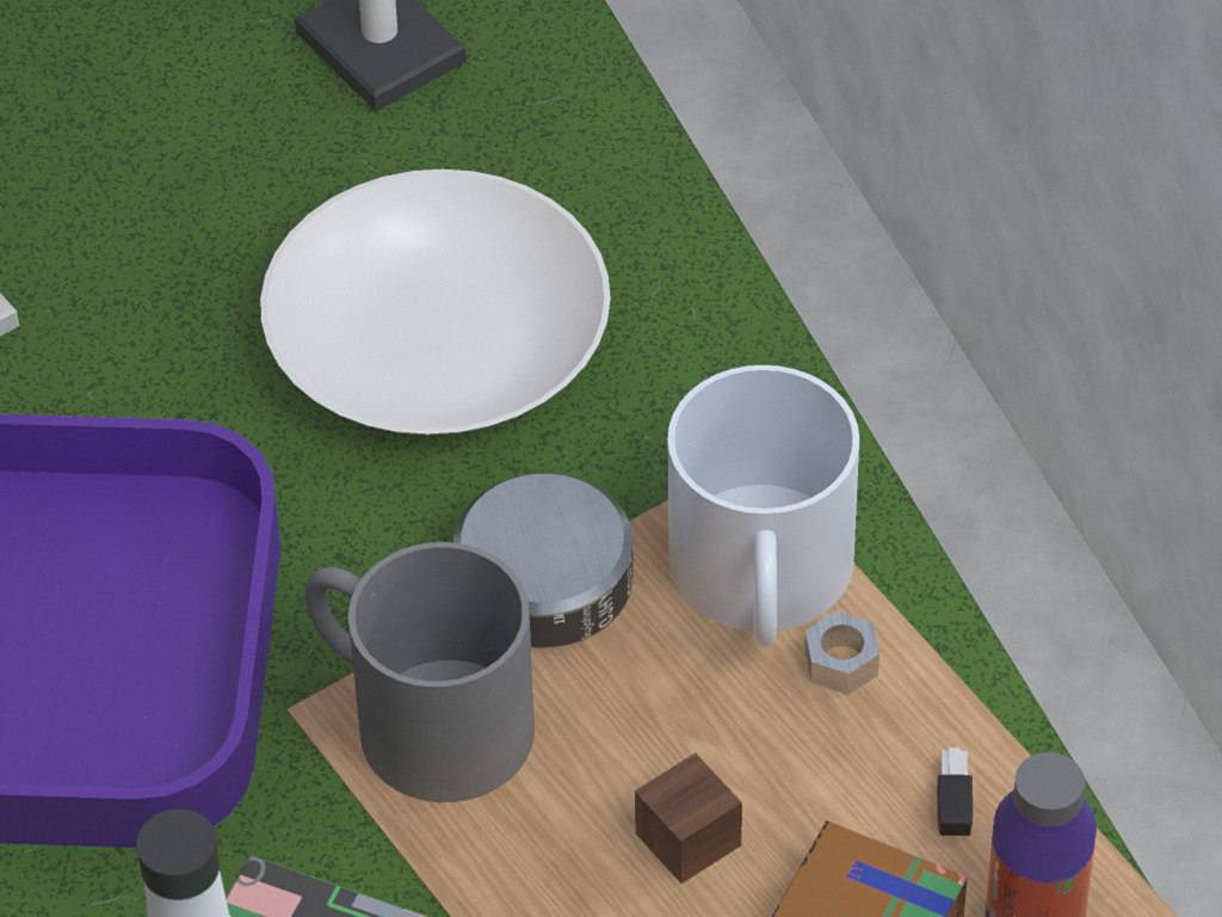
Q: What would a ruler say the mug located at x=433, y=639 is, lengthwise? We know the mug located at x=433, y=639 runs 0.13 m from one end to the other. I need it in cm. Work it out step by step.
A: Actual span = 13.0 cm (from the question)
Answer: 13.0 cm
